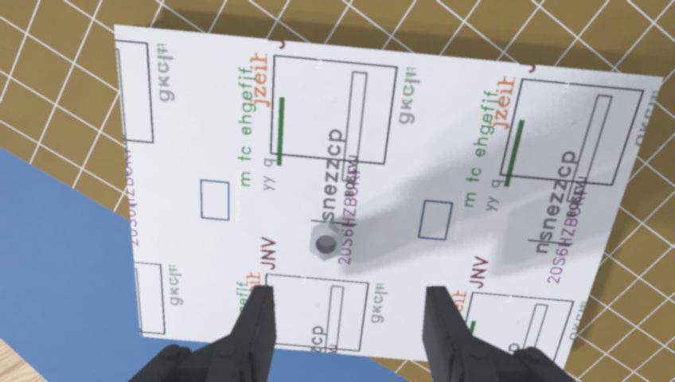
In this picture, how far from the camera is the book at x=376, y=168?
15.6cm.
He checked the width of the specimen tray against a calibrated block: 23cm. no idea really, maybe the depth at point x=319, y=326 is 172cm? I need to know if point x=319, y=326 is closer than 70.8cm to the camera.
Yes.
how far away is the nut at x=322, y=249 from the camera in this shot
16.4cm.
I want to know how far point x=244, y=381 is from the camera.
10.9cm.
